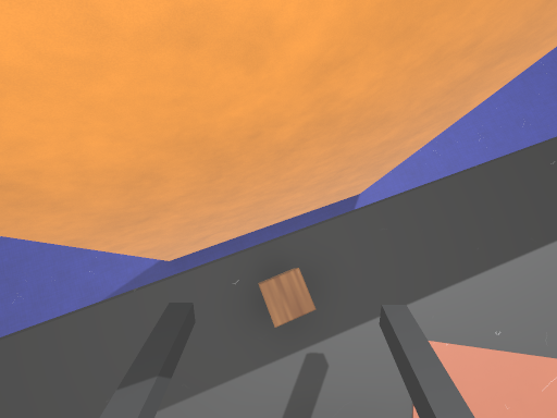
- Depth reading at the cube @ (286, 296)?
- It's roughly 0.189 meters from the lens.
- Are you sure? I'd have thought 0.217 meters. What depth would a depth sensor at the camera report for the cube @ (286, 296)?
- Estimated at 0.189 meters.
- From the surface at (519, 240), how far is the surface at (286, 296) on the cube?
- Approximately 0.2 meters.
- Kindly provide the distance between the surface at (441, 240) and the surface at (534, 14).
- Just about 0.242 meters.
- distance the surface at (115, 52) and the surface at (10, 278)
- That's roughly 1.117 meters.
